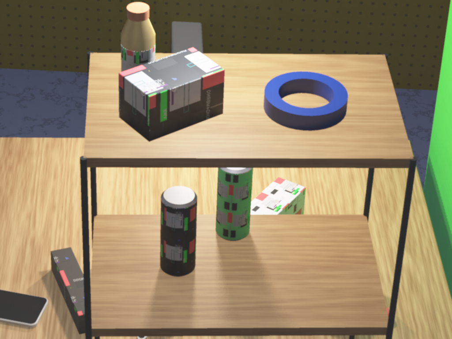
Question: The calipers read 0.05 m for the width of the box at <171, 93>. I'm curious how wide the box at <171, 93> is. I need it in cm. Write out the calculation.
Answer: Physical size ≈ 5.0 cm (as stated)
Answer: 5.0 cm
